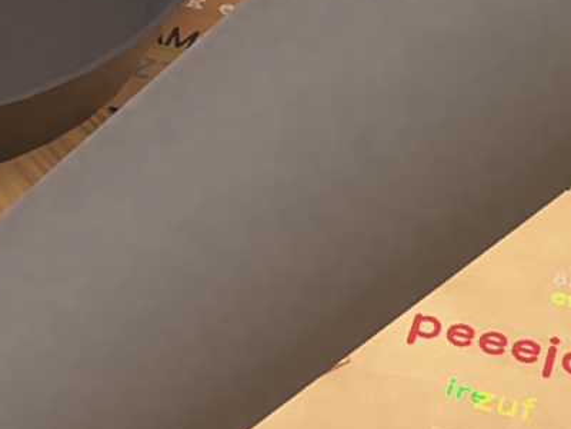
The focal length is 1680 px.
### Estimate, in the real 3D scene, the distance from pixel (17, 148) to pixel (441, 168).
~313 millimeters

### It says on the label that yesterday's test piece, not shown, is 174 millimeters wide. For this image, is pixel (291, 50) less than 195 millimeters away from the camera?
No

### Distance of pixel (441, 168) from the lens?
~268 millimeters

